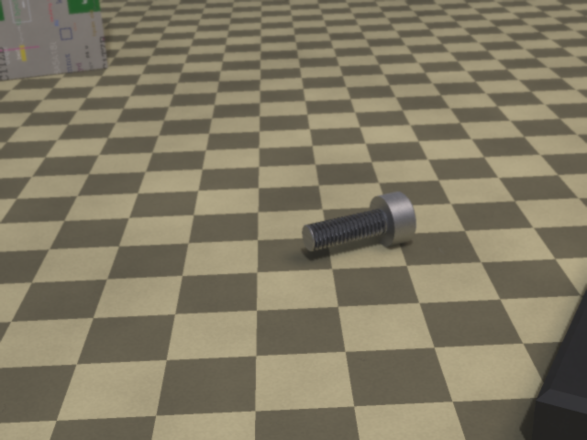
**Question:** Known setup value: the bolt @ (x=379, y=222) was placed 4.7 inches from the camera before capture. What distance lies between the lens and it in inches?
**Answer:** Along the camera's viewing axis, the bolt @ (x=379, y=222) is 4.7 inches out.

